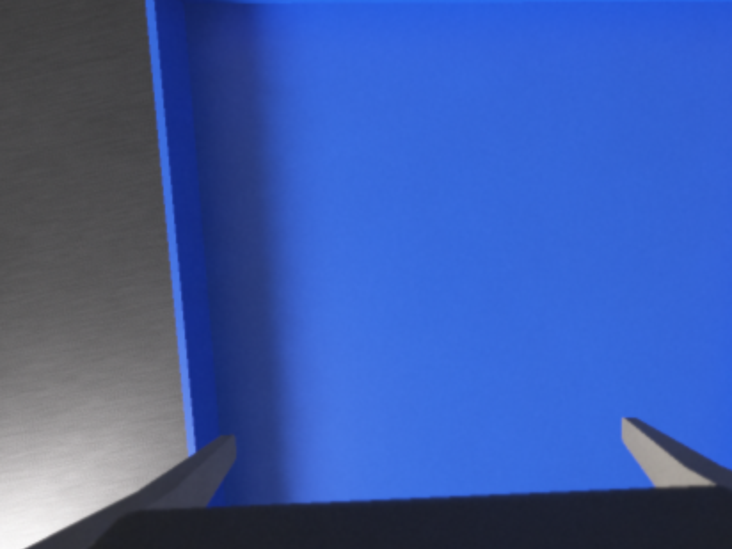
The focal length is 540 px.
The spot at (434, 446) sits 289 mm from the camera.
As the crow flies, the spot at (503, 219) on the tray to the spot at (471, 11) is 99 mm.
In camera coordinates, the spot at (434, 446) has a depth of 289 mm.
